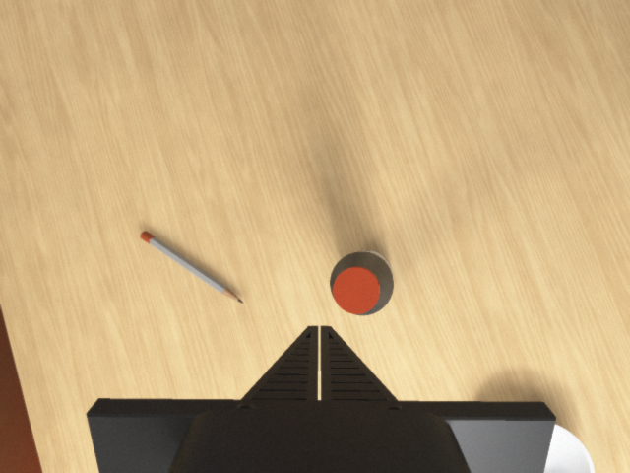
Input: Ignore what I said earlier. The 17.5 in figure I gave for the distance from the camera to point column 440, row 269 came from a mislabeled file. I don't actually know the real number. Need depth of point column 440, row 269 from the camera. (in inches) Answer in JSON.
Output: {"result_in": 14.5}
